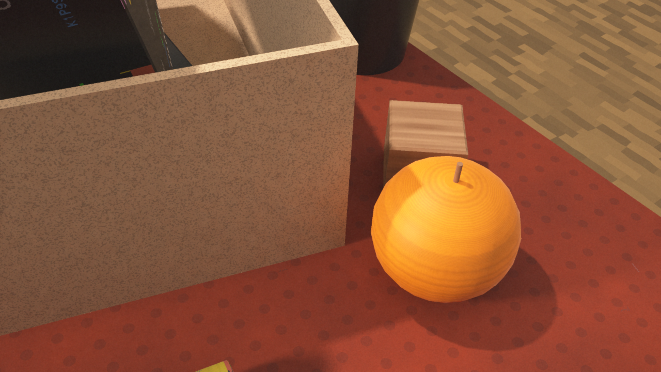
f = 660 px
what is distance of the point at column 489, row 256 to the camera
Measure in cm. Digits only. 27.3
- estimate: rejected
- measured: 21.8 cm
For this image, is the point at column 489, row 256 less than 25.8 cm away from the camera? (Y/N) Y
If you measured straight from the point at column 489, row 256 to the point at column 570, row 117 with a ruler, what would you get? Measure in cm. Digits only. 117.7
